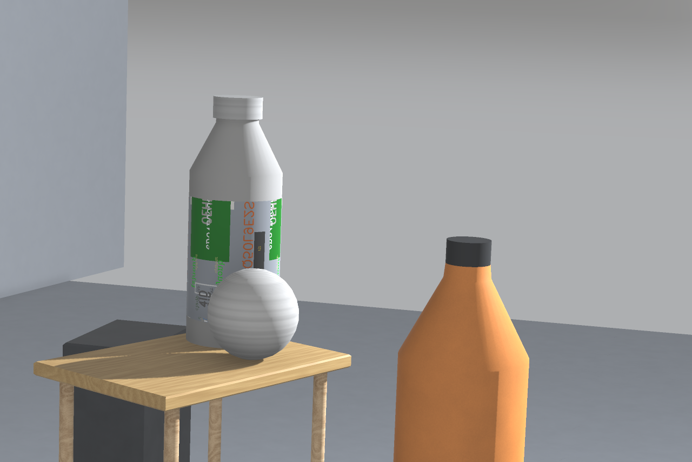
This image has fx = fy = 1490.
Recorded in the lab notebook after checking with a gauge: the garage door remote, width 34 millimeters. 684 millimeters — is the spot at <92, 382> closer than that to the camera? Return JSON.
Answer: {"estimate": false}
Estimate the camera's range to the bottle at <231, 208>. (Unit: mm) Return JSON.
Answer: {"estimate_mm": 885}
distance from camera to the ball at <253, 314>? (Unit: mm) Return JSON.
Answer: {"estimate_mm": 842}
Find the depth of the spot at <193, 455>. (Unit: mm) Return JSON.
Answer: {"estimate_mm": 3726}
